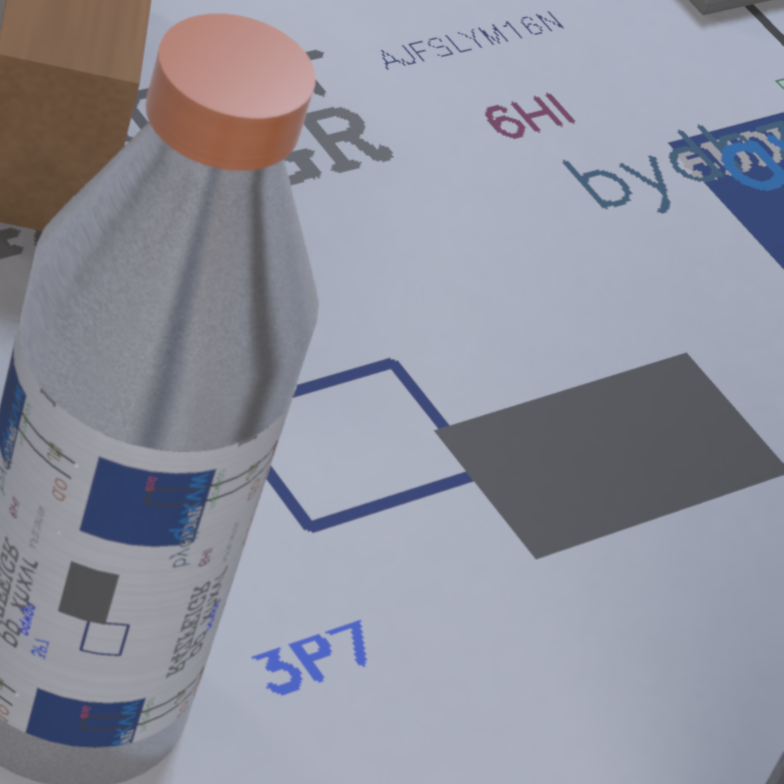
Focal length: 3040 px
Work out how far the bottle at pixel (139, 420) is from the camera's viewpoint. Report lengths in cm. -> Approximately 59.4 cm
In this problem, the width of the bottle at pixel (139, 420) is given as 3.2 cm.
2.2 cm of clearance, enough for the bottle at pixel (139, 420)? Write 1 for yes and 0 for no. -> 0
